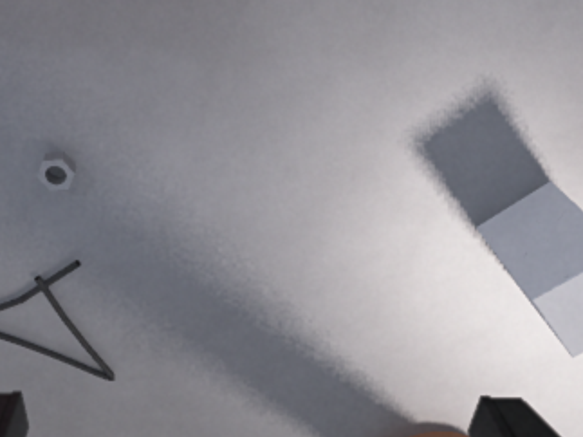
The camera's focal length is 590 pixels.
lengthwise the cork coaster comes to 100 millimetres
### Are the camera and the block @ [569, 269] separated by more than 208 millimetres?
yes

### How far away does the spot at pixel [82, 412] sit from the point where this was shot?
I'd say 376 millimetres.

